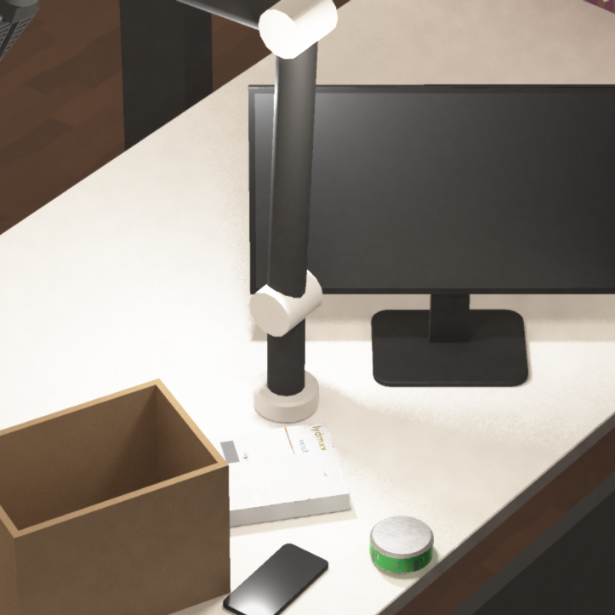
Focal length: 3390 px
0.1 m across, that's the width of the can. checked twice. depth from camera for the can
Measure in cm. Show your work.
Actual span ≈ 10.0 cm (as stated)
Edges: (369, 544), (433, 544)
Span in the image = 433 − 369 = 64 px
Distance = focal length × actual span ÷ span in the image = 3390 × 10.0 ÷ 64 = 529.7 cm
